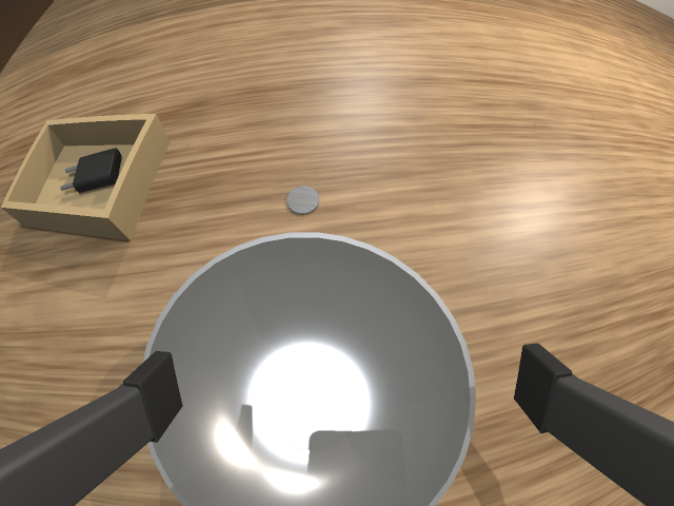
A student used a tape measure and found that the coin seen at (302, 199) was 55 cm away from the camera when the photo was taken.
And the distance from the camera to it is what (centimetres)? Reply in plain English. Relative to the camera, the coin seen at (302, 199) sits at a depth of 55 cm.
